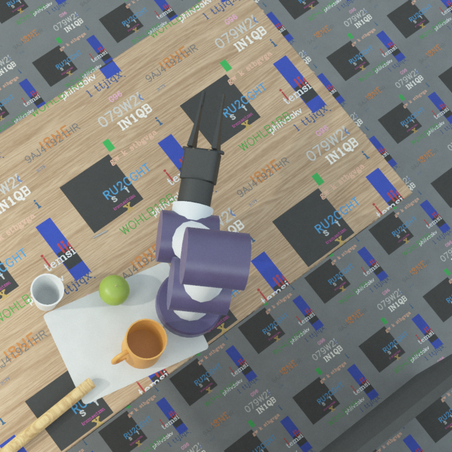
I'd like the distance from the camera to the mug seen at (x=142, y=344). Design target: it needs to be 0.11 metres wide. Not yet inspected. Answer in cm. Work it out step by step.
Actual span ≈ 8.5 cm
Edge pixels: (124, 337), (160, 356)
Span in the image = √((160 − 124)² + (356 − 337)²) = 41 px
Focal length ≈ 1290 px
Distance = focal length × actual span ÷ span in the image = 1290 × 8.5 ÷ 41 = 267.4 cm
